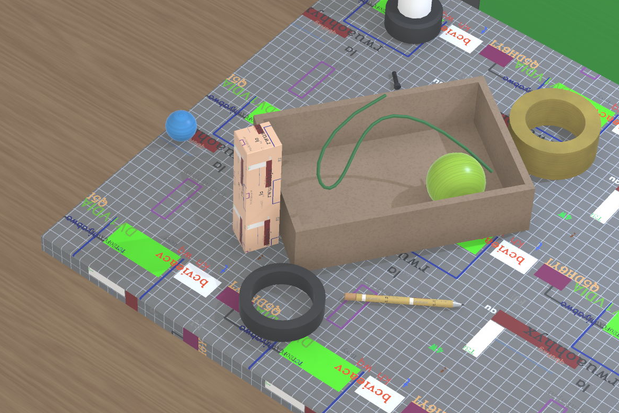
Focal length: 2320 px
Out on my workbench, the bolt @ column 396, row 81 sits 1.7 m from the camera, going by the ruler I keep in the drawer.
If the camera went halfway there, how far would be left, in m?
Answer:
0.85 m.
